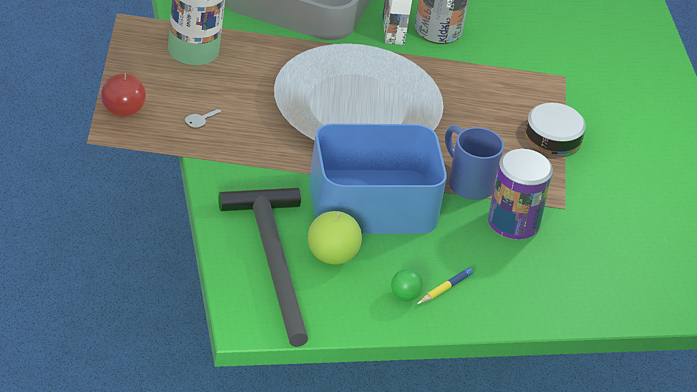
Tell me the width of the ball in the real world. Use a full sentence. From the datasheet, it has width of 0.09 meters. The width across the ball works out to 0.09 meters.
